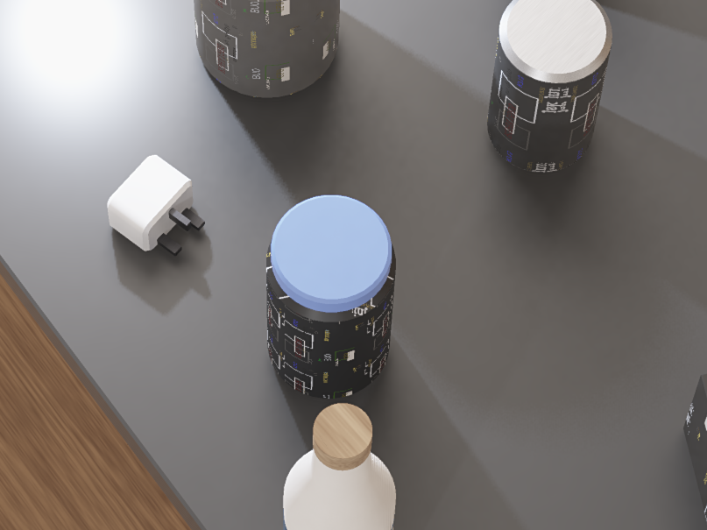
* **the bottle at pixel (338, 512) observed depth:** 1.51 meters
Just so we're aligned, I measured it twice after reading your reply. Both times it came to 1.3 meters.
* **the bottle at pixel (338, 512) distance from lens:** 1.3 meters
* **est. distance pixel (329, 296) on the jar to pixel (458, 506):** 0.15 meters
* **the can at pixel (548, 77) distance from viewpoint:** 1.44 meters
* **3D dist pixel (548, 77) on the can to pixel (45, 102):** 0.28 meters
